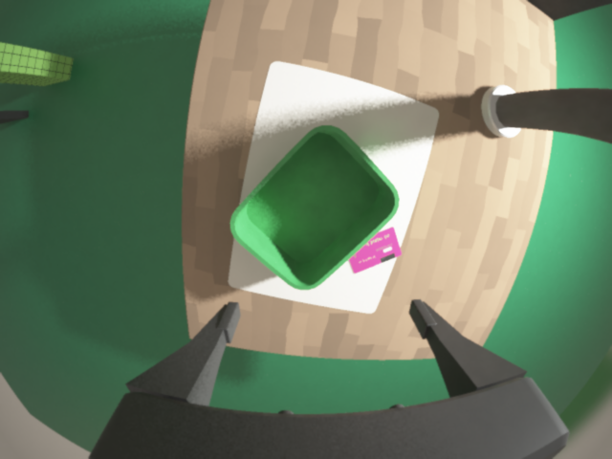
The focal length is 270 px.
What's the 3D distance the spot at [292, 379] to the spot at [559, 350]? ~240.4 cm
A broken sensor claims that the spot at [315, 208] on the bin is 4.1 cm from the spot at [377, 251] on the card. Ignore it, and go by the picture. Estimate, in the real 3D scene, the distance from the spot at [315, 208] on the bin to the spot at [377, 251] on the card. ~12.3 cm
